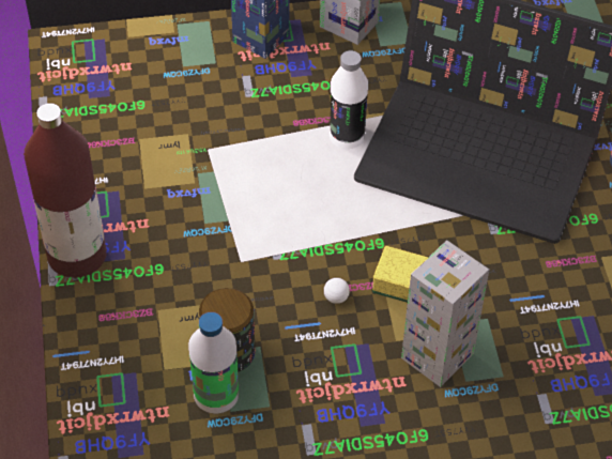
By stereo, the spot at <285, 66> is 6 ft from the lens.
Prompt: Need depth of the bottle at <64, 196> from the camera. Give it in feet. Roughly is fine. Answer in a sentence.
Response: The bottle at <64, 196> sits 5 ft from the camera.

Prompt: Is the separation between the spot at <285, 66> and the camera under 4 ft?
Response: no

